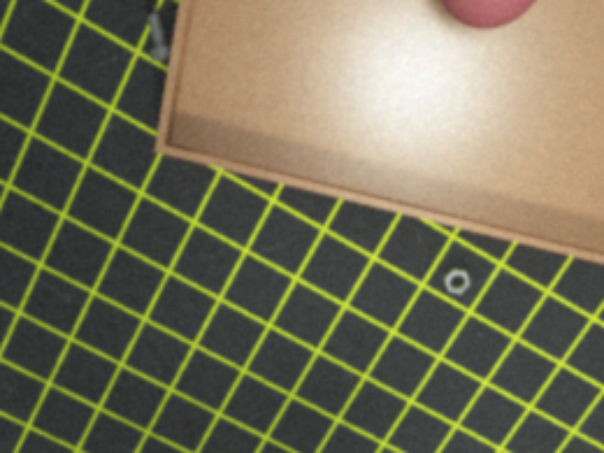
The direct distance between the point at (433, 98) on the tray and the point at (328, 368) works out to 12 centimetres.
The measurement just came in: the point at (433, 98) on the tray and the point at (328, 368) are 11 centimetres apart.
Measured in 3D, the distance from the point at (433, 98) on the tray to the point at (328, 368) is 11 centimetres.
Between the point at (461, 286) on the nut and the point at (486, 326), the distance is 2 centimetres.
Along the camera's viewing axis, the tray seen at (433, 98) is 27 centimetres out.
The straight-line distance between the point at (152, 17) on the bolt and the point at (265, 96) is 5 centimetres.
